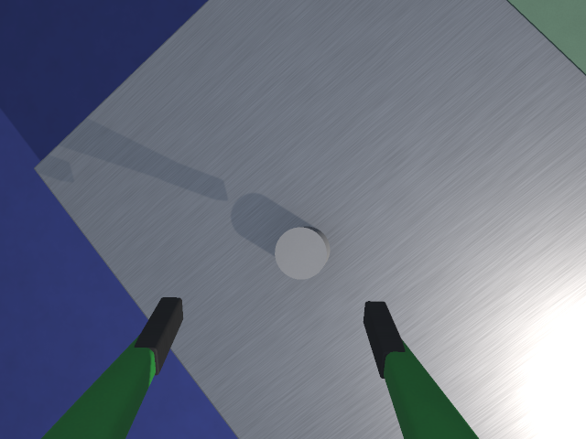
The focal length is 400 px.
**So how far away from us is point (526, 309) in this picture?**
I'd say 0.243 meters.

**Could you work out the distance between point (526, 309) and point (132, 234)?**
I get 0.262 meters.

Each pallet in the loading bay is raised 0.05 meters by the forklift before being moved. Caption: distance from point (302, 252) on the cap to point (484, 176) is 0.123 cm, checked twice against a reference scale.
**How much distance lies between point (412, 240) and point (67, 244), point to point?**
Around 0.994 meters, point to point.

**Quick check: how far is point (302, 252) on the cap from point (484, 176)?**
I think there's been a mix-up: it looks like 0.123 meters, not 0.123 cm.

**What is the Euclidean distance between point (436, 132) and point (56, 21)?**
About 1.12 meters, straight-line.

